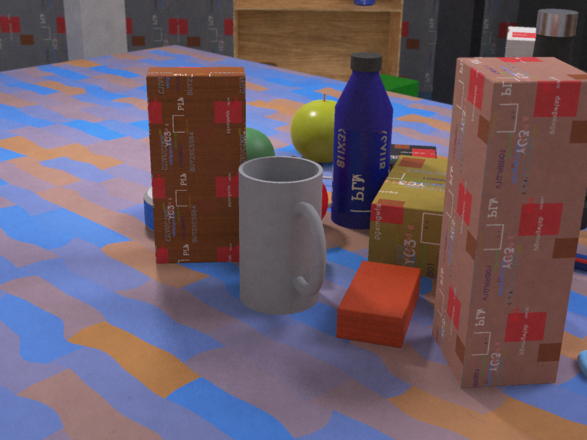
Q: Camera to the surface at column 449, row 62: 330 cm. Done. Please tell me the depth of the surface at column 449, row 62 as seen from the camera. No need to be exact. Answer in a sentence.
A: It's 330 cm away.
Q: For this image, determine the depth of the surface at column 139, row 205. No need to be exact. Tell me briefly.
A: 80 cm.
